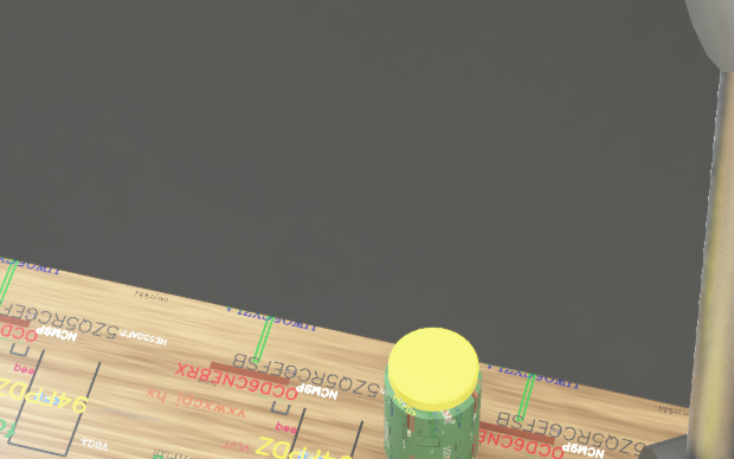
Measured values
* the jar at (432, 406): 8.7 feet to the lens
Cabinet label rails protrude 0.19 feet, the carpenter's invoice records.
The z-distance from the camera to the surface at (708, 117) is 13.2 feet.
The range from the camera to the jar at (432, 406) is 8.7 feet.
